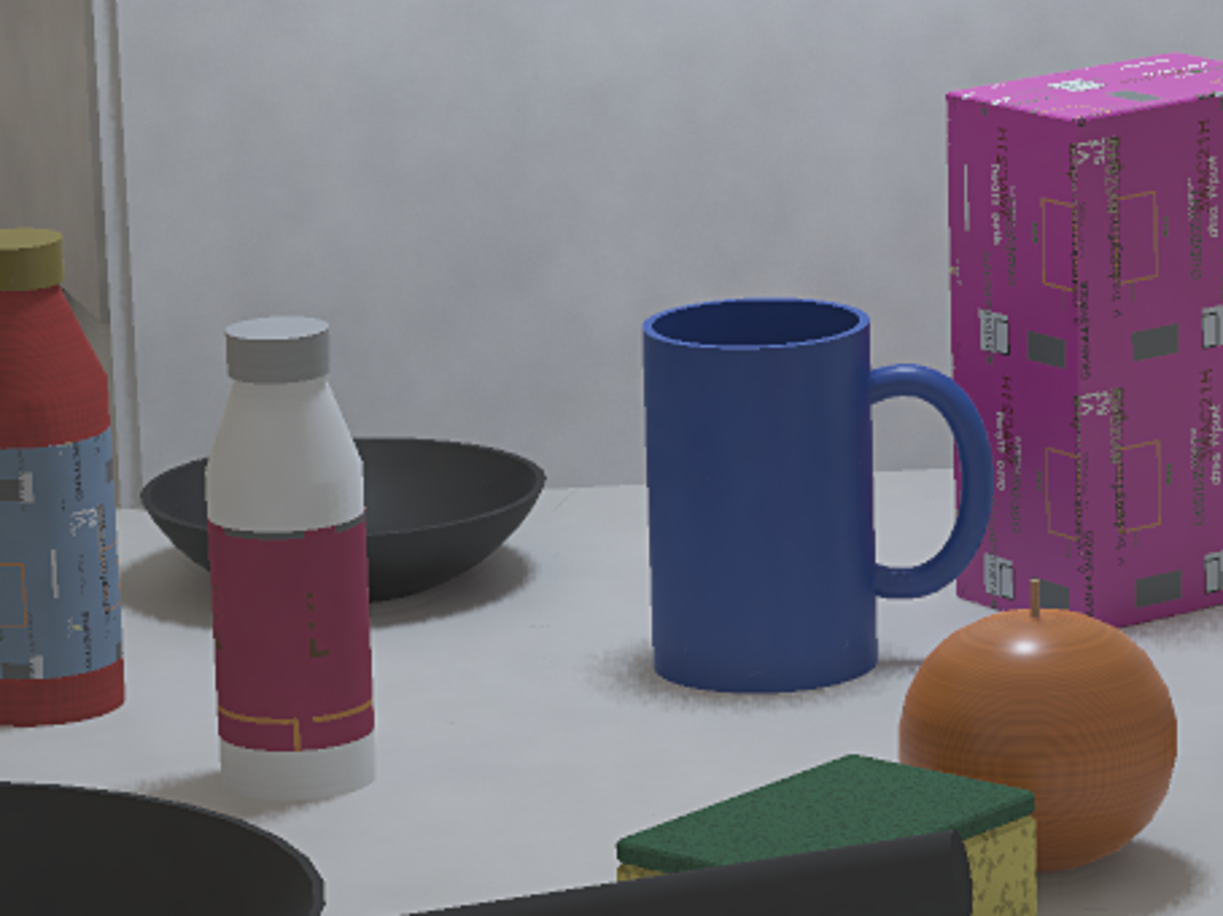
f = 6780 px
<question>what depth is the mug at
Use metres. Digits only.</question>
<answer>2.04</answer>
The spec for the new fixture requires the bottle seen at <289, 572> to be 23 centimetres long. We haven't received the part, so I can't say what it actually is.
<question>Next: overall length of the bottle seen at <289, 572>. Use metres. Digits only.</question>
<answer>0.14</answer>
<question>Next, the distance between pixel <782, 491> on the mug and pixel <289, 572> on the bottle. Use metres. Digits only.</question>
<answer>0.17</answer>
